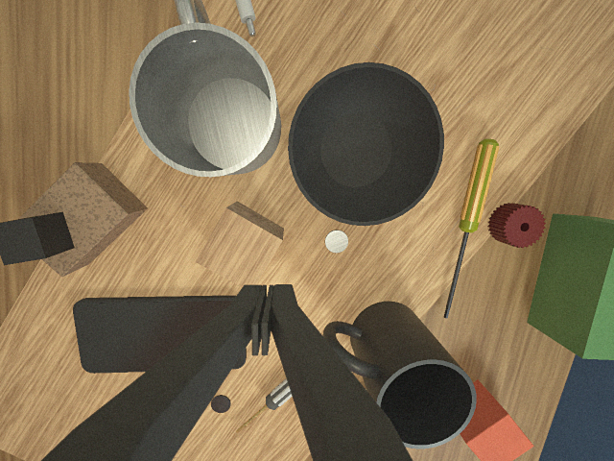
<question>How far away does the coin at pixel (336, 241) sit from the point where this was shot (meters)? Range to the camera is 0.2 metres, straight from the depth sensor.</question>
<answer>0.2 metres</answer>
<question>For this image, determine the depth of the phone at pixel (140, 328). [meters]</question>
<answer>0.2 metres</answer>
